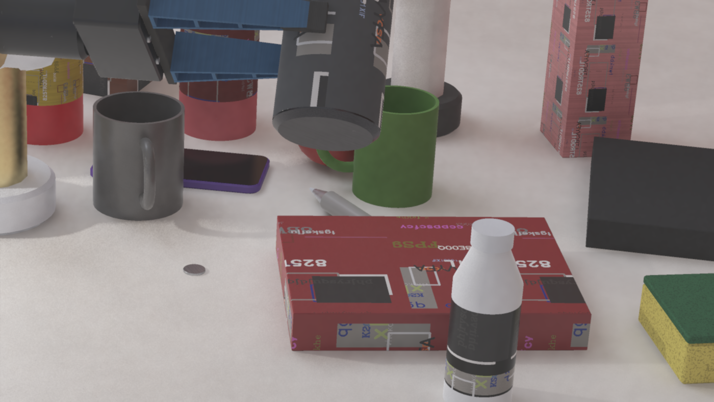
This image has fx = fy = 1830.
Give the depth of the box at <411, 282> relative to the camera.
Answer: 4.7 feet
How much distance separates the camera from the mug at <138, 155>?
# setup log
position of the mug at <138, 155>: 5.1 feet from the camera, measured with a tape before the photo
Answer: 5.1 feet
